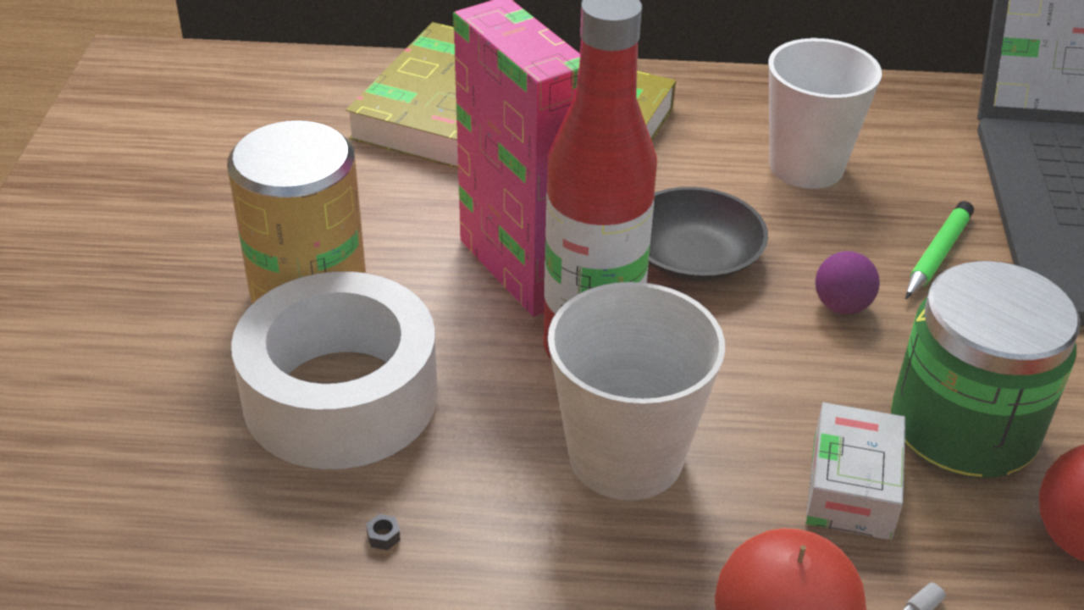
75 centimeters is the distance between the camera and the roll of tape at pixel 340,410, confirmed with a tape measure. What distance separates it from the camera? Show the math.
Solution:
Depth = 75.0 cm, as given
So the depth is 75.0 cm.
